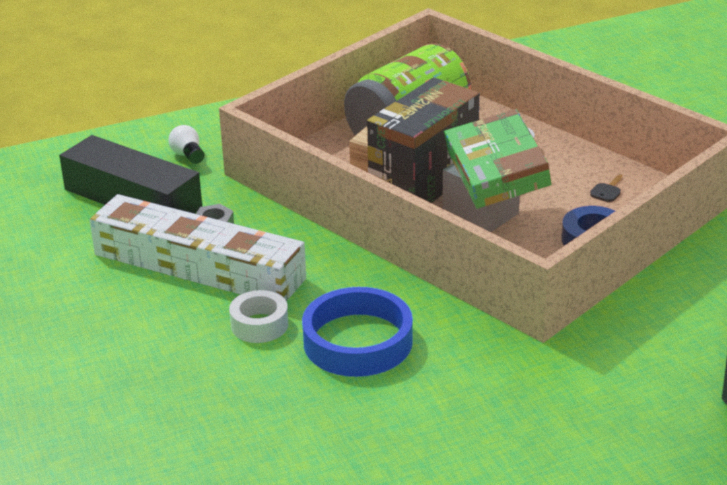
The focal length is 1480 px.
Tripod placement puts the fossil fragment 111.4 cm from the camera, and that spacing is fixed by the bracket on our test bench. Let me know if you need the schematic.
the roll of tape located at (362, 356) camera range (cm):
118.6
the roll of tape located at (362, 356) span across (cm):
8.9
